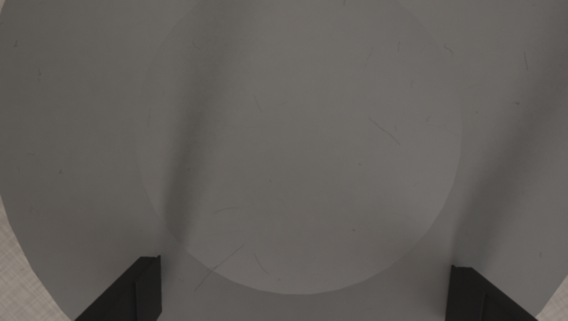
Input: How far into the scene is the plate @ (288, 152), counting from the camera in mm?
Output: 120 mm or so.
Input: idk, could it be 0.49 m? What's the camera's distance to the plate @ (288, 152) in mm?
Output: 120 mm, roughly.
